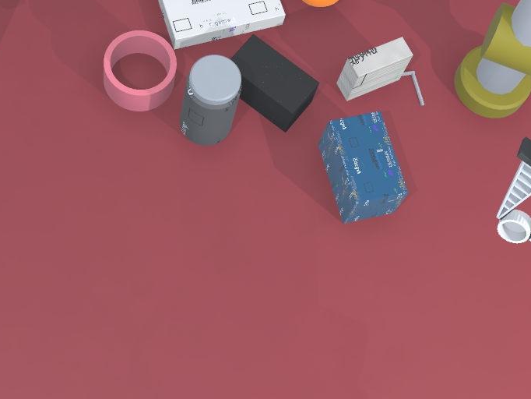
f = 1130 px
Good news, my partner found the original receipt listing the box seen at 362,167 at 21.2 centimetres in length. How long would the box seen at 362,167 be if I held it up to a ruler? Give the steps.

True span ≈ 21.2 cm (from the question)
No estimate is needed, so the answer is 21.2 cm.
